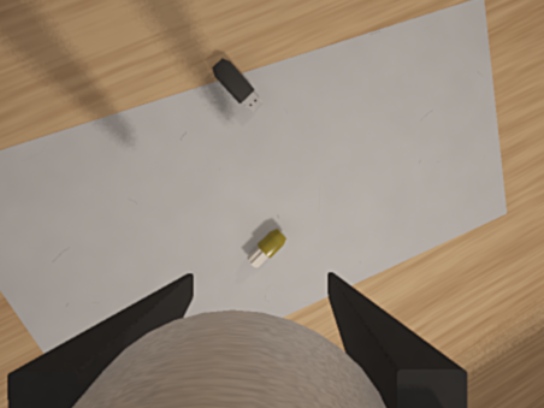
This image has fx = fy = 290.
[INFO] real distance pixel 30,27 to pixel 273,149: 19.1cm
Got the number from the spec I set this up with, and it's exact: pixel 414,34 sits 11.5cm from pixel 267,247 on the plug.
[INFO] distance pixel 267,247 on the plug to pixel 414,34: 11.5cm
